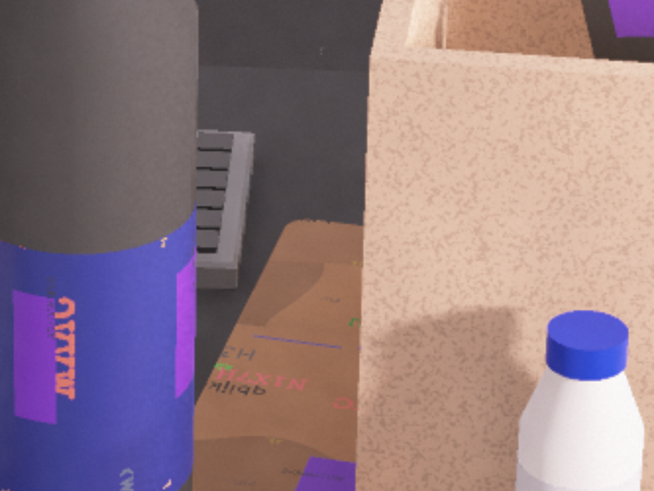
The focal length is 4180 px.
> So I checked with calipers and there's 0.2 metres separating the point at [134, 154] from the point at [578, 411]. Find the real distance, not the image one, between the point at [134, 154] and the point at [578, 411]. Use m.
0.2 metres
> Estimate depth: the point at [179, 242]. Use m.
About 1.7 metres
